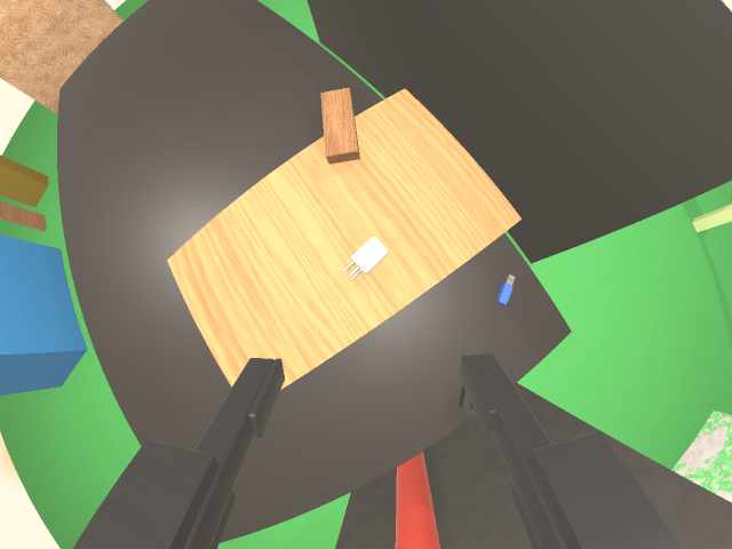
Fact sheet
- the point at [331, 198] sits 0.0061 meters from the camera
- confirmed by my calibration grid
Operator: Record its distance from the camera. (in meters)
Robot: Roughly 0.384 meters. The 0.0061 meters figure must have the wrong number or unit.
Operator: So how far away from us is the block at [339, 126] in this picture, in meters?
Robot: about 0.371 meters
